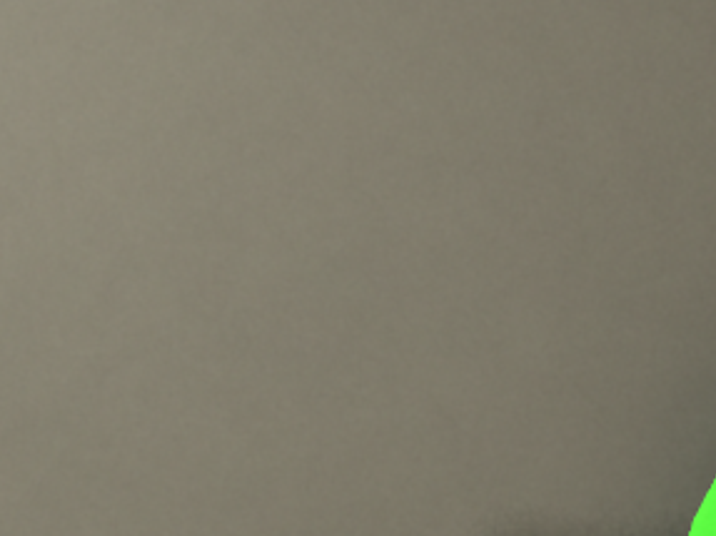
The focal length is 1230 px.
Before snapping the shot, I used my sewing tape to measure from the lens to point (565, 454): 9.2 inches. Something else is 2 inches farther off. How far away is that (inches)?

11.2 inches

